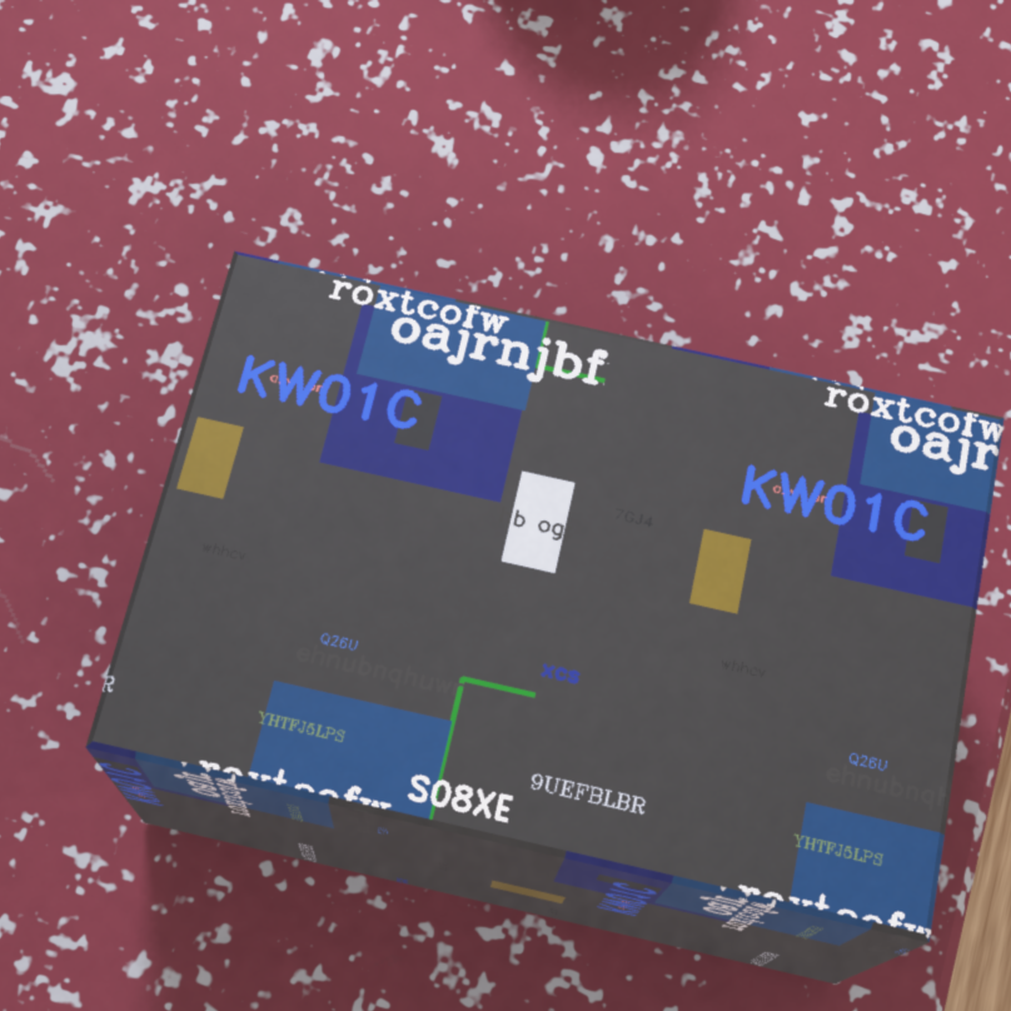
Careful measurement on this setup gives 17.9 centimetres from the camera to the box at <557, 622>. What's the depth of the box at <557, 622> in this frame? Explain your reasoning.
Distance from the camera ~ 17.9 cm (given)
Answer: 17.9 cm
